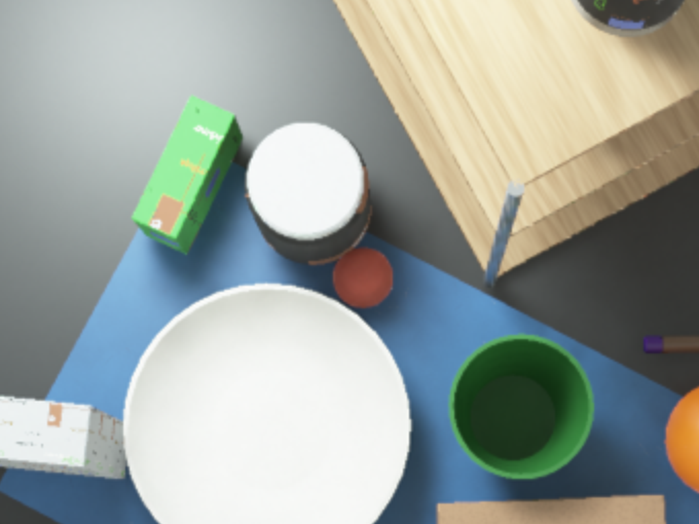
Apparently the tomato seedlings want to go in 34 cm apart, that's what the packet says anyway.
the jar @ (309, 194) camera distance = 136.1 cm
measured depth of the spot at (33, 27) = 149.8 cm
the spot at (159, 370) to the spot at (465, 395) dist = 20.2 cm
